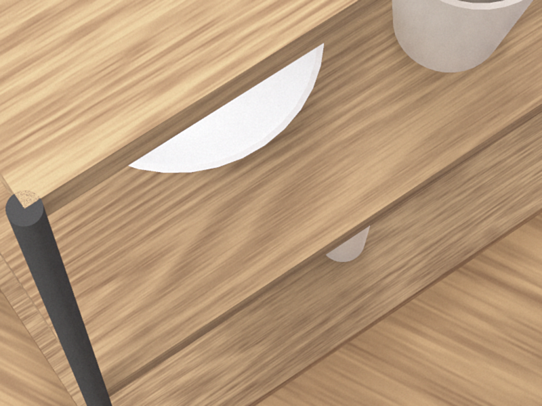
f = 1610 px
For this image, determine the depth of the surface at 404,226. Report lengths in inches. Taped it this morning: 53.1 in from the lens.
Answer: 53.1
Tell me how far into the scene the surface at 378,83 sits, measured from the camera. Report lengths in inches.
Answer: 39.5
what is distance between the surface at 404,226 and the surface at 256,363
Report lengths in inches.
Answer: 6.7
